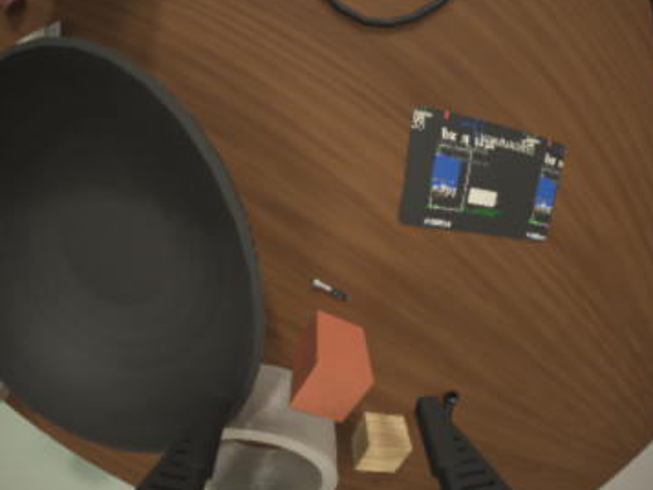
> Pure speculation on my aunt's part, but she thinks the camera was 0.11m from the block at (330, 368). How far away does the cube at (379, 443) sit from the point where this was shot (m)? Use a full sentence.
The distance from the camera to the cube at (379, 443) is 0.17m.
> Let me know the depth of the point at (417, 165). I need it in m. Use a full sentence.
The camera is separated from the point at (417, 165) by 0.141m.
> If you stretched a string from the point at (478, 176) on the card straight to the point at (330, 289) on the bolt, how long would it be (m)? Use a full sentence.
Measured point to point, the point at (478, 176) on the card and the point at (330, 289) on the bolt are 0.089m apart.
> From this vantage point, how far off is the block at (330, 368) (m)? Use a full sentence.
The distance from the camera to the block at (330, 368) is 0.128m.
